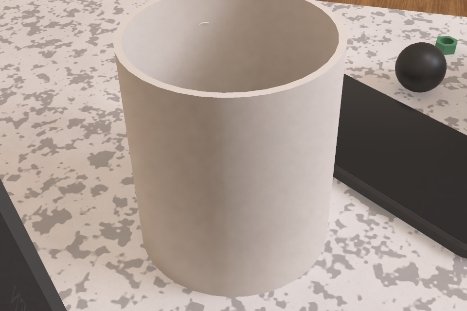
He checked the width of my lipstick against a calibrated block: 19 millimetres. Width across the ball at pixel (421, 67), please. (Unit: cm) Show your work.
Depth ≈ 37.6 cm
Endpoints: (395, 67), (446, 67)
Size in the image = 446 - 395 = 51 px
Focal length ≈ 650 px
Physical size = depth × size in the image / focal length = 37.6 × 51 / 650 = 3.0 cm
